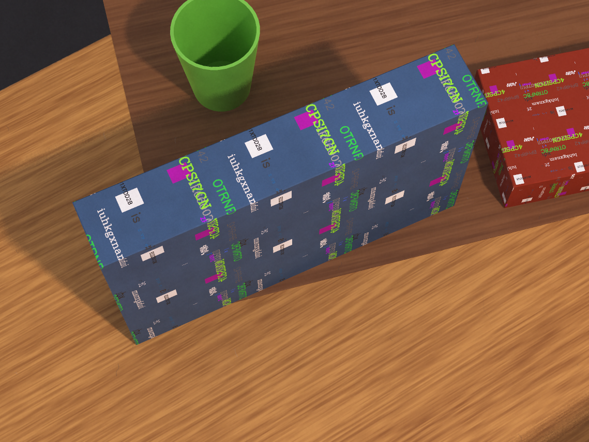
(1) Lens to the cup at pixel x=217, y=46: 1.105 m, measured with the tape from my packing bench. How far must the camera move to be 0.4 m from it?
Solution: 0.705 m
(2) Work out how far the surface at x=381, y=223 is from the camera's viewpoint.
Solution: 1.03 m
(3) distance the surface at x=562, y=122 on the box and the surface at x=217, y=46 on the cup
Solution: 0.32 m
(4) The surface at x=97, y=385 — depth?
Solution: 1.019 m
